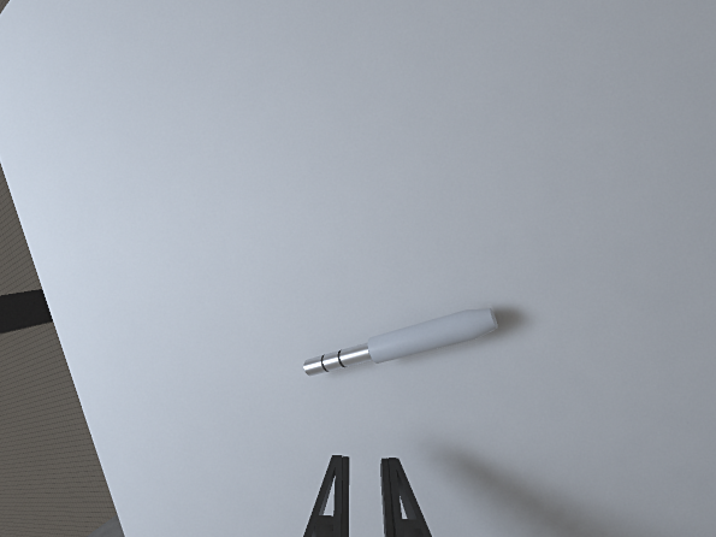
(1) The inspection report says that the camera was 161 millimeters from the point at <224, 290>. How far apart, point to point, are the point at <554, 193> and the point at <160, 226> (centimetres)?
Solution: 16 centimetres.
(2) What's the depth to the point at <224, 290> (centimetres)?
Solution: 16.1 centimetres.
